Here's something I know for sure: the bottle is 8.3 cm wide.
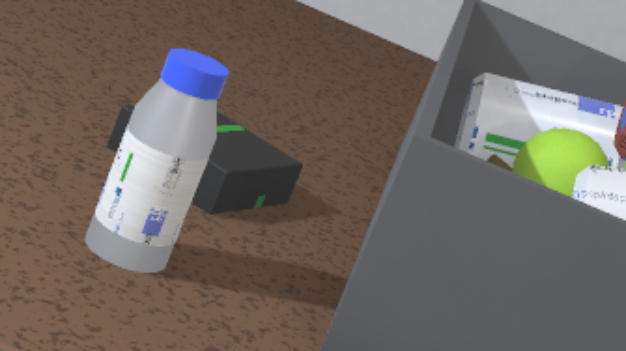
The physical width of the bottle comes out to 8.3 cm.
